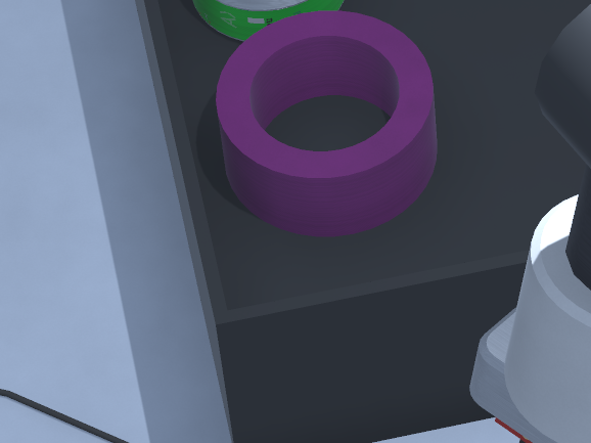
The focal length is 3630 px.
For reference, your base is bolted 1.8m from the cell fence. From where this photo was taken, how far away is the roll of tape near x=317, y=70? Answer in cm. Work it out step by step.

Real size ≈ 10.8 cm
Edge pixels: (221, 138), (433, 108)
Size in pixels = √((433 - 221)² + (138 - 108)²) = 214 px
Distance = focal length · real size / size in pixels = 3630 · 10.8 / 214 = 183.2 cm
